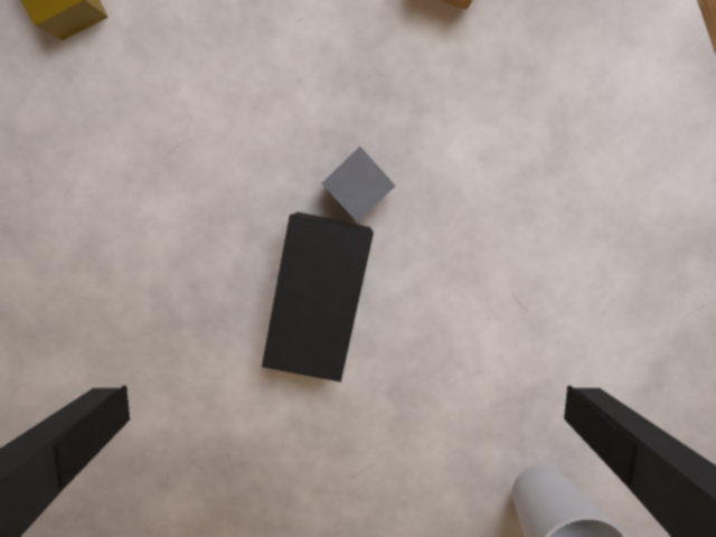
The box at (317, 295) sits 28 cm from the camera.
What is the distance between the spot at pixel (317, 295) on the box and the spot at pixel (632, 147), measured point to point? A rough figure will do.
It comes to 26 cm.
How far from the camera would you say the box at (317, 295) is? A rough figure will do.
Depth: 28 cm.
